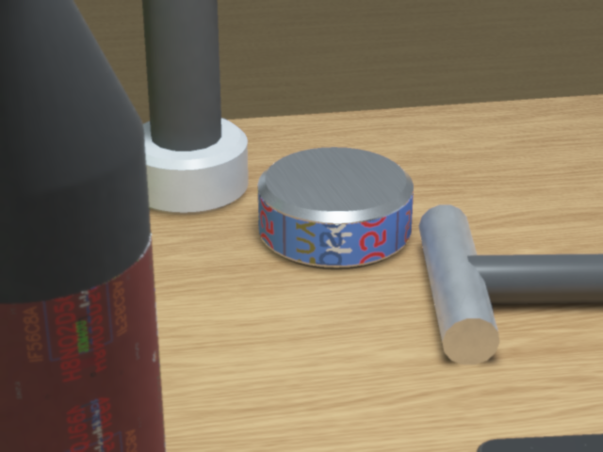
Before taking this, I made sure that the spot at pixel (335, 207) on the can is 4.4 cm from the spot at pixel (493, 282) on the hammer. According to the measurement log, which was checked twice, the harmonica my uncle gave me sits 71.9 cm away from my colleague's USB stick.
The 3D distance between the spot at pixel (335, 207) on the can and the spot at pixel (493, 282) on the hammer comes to 4.4 cm.
